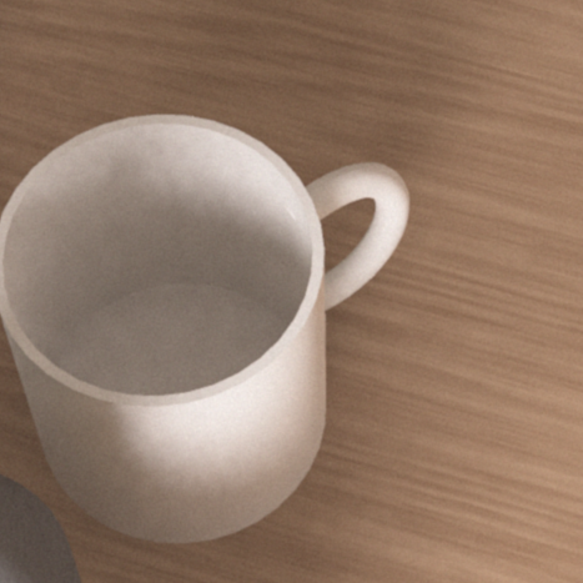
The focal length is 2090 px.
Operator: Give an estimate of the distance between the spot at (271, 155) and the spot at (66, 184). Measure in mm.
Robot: 60mm
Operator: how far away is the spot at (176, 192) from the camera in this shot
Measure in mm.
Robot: 611mm
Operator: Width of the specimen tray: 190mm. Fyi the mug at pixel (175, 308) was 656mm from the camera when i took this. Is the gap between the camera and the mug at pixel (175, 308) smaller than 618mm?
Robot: no
